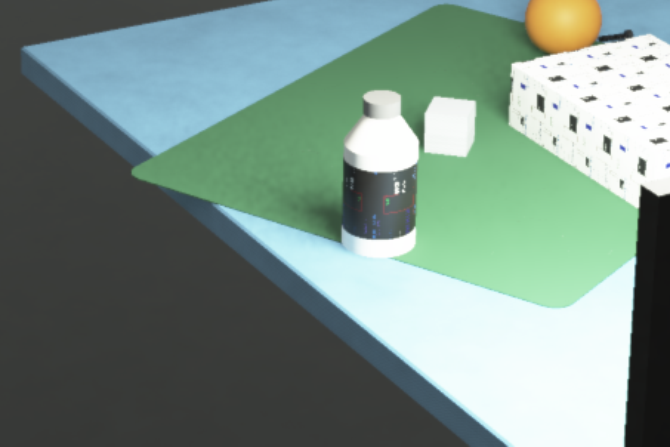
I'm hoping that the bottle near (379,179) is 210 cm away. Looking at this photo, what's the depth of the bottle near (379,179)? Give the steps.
Real size ≈ 13.4 cm
Edge pixels: (378, 256), (382, 91)
Size in the image = √((382 − 378)² + (256 − 91)²) = 165 px
Focal length ≈ 2660 px
Distance from the camera = focal length × real size / size in the image = 2660 × 13.4 / 165 = 216.0 cm
